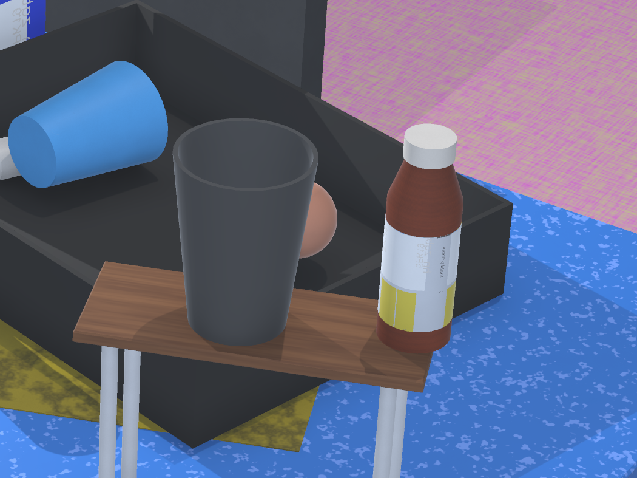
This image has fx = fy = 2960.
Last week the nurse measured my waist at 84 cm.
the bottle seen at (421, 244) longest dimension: 14 cm.
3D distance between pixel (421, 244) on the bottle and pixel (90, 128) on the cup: 52 cm.
